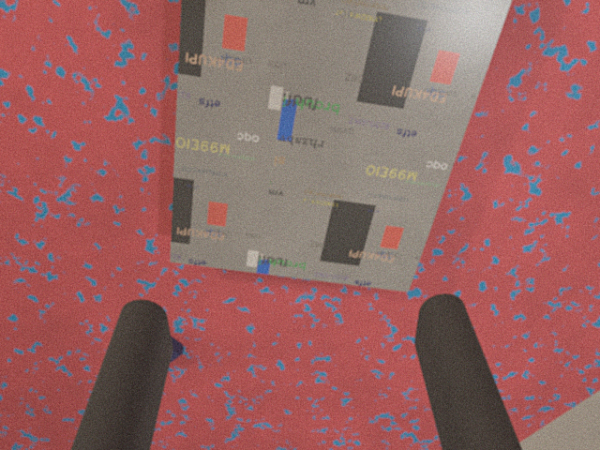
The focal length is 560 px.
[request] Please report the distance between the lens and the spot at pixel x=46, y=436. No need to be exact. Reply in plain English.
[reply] Somewhere near 21 inches.
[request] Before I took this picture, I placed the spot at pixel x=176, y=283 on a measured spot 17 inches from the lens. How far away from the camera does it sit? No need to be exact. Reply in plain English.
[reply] From what you told me, 17 inches.
